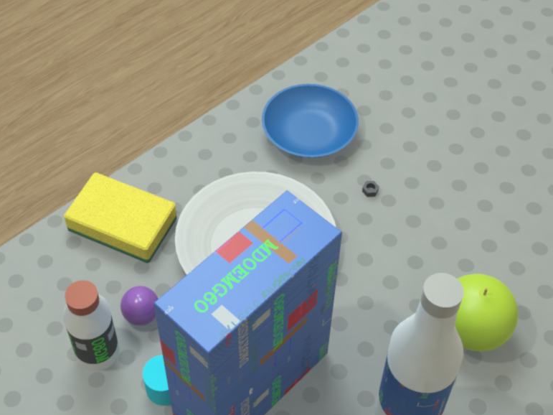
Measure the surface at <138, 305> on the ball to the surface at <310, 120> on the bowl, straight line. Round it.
33cm
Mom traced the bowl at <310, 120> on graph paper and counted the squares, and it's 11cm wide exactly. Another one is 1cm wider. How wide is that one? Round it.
12cm
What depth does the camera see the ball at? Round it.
93cm
